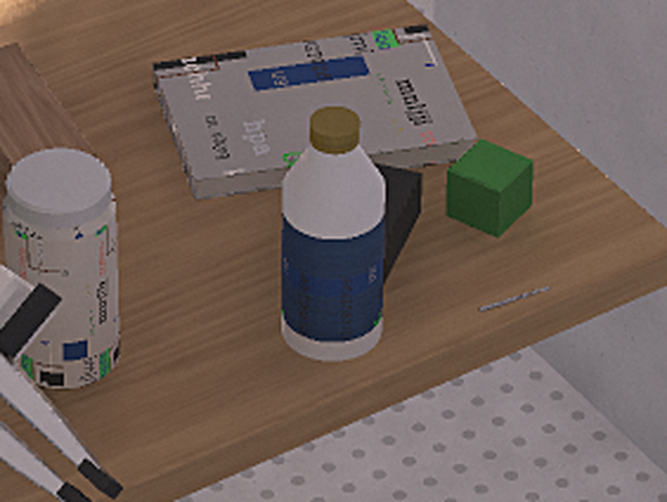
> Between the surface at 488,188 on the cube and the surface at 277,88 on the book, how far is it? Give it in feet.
approximately 0.6 feet
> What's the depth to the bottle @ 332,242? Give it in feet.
approximately 8.4 feet
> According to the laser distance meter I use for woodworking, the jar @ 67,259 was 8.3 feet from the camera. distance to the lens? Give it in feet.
8.3 feet
